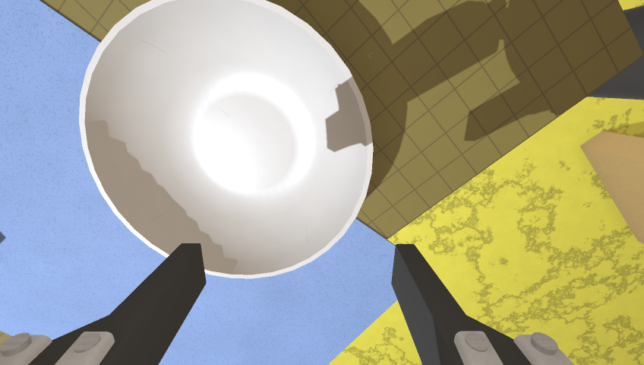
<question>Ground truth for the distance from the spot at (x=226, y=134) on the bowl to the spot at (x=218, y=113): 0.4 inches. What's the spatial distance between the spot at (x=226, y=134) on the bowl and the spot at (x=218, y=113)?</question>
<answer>0.4 inches</answer>
